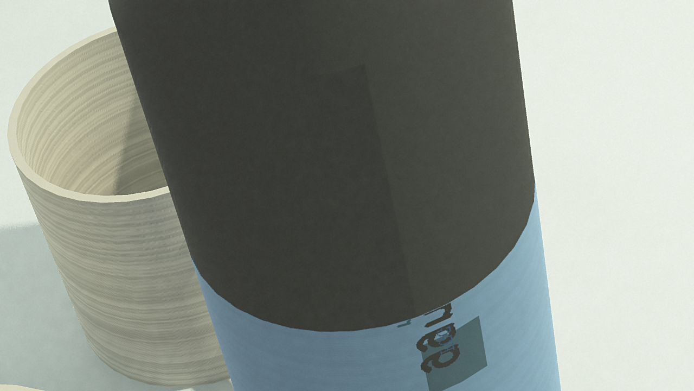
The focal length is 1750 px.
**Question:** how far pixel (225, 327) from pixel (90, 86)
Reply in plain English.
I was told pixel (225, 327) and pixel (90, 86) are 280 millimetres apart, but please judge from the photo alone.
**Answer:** ~206 millimetres

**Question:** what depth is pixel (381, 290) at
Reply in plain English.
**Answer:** Depth: 396 millimetres.

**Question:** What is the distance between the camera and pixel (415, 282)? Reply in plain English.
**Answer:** Its depth is about 397 millimetres.

